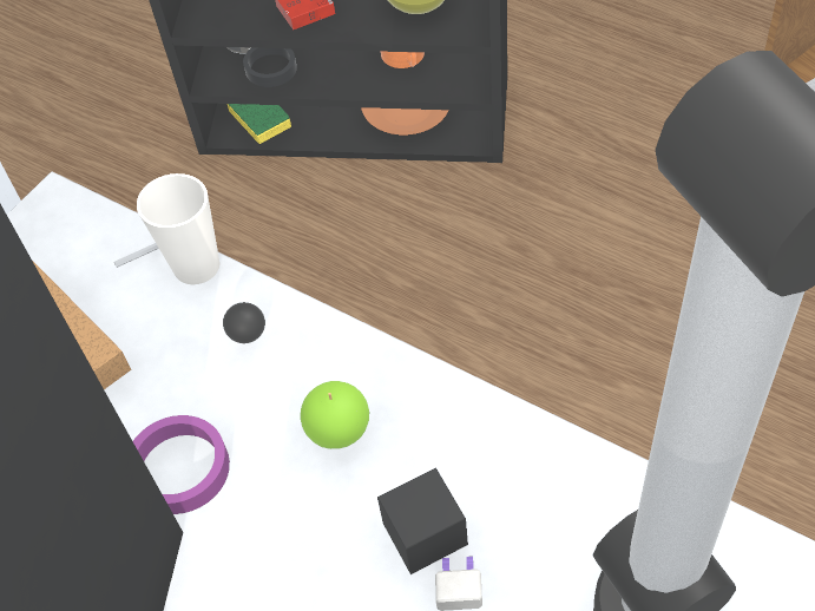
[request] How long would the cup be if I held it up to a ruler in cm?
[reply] 12 centimeters
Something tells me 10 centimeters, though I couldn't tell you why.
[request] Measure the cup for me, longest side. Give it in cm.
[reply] 12 centimeters
